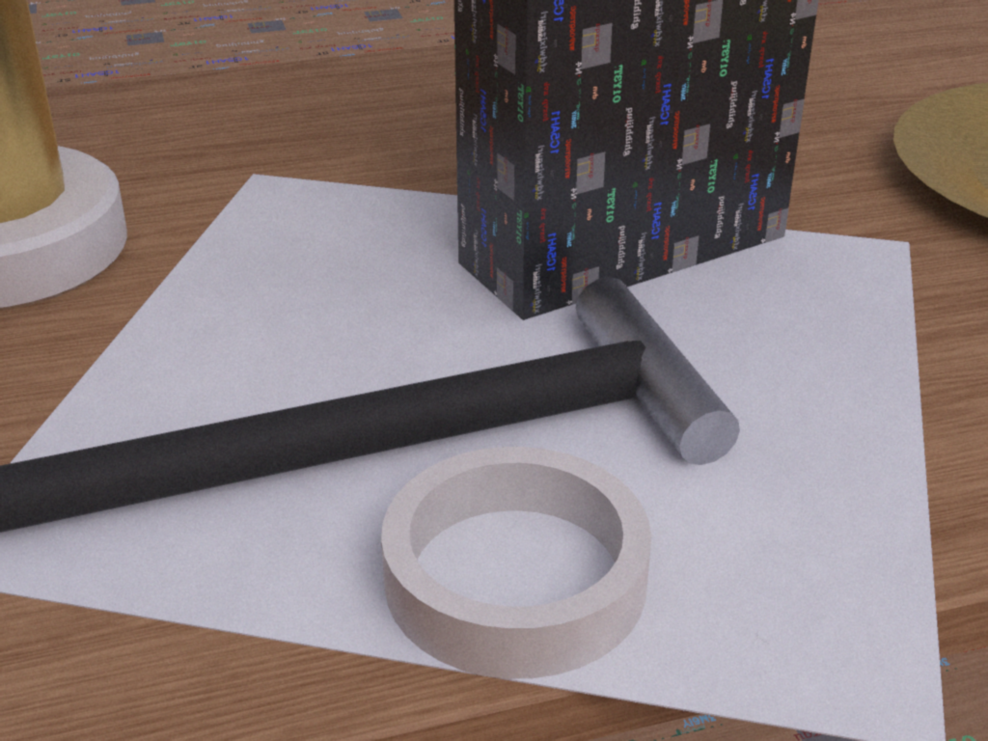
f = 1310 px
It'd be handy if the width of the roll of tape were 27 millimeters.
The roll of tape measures 91 millimeters across.
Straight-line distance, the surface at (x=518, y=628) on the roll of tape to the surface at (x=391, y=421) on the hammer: 127 millimeters.
